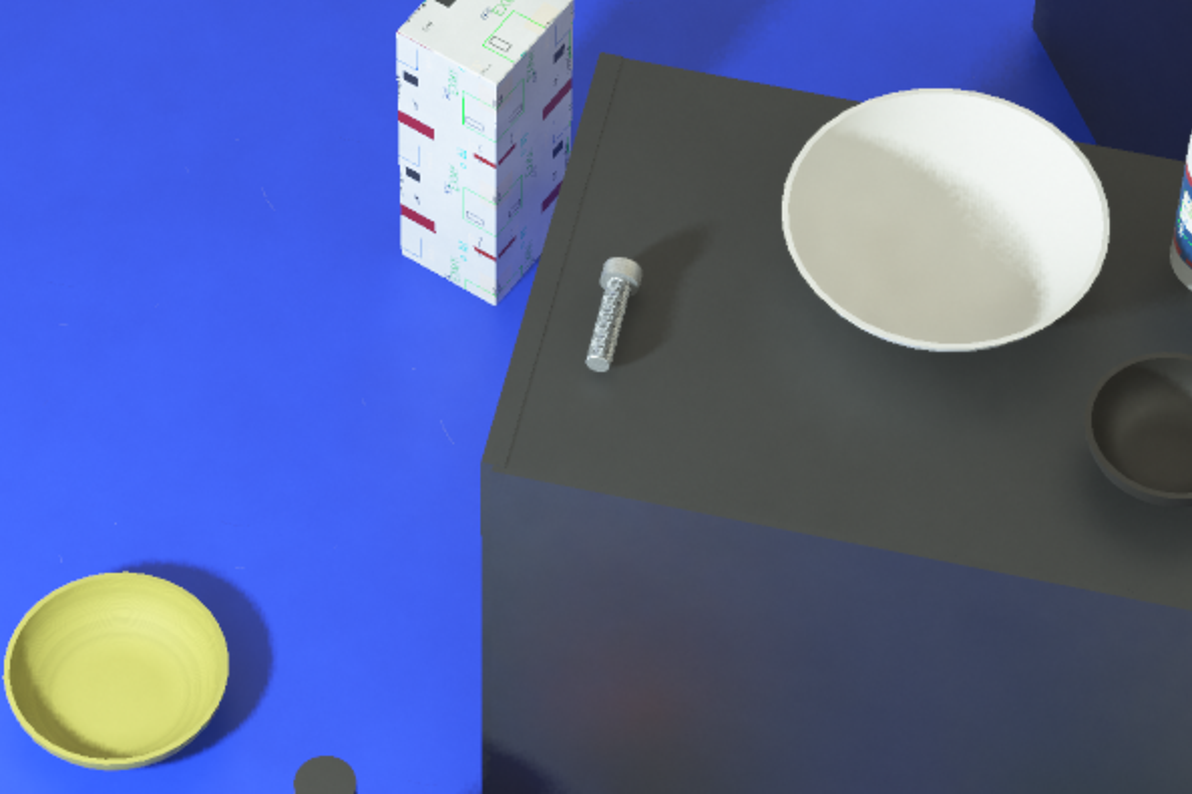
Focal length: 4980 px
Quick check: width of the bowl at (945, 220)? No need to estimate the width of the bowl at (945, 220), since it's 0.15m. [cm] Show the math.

True size = 15.0 cm (your figure)
No estimate is needed, so the answer is 15.0 cm.
